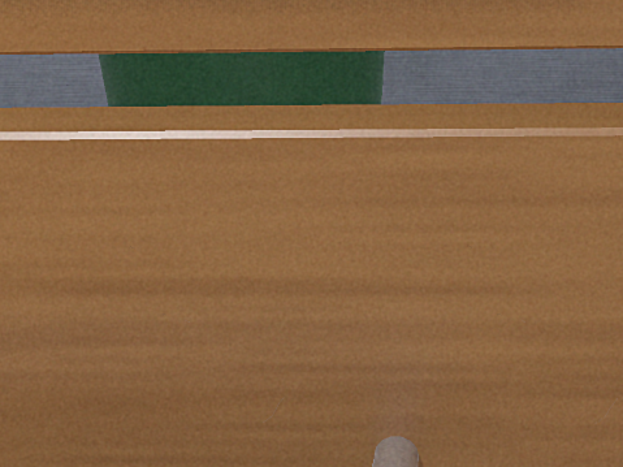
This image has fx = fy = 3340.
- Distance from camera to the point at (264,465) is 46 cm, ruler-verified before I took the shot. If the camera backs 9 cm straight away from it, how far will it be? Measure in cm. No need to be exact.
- 55 cm
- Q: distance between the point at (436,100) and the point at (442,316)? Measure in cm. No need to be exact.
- Approx. 21 cm
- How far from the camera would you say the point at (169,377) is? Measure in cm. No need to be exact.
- Approx. 46 cm
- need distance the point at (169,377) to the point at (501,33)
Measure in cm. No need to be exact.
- Approx. 7 cm
